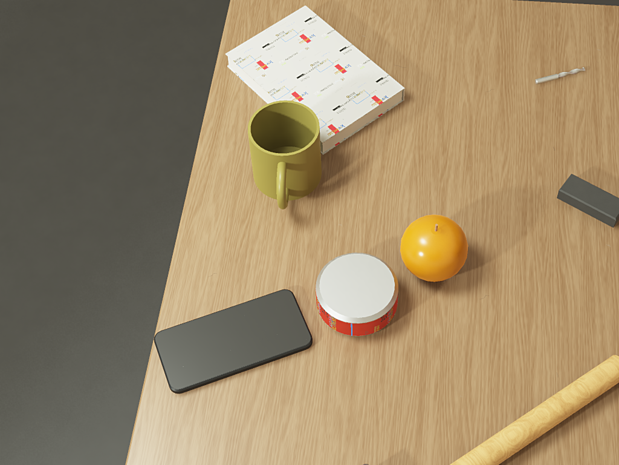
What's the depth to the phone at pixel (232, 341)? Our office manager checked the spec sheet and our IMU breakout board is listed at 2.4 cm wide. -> 109 cm
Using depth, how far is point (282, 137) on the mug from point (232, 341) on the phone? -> 26 cm
